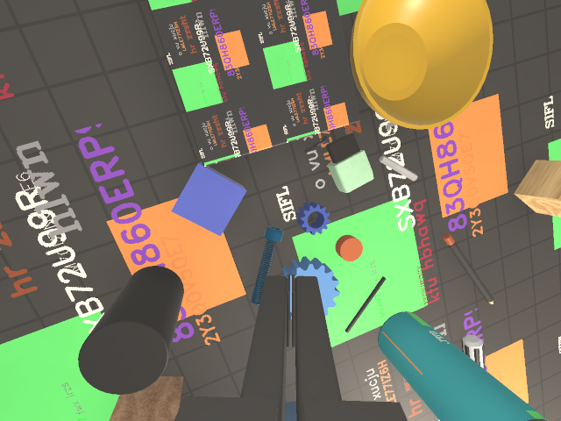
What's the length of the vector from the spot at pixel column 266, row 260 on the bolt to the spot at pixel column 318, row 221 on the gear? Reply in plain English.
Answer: 58 mm or so.
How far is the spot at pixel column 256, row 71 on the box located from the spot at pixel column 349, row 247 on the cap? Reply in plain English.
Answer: The distance is about 165 mm.
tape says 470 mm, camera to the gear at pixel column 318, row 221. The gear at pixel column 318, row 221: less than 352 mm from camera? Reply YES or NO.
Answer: NO
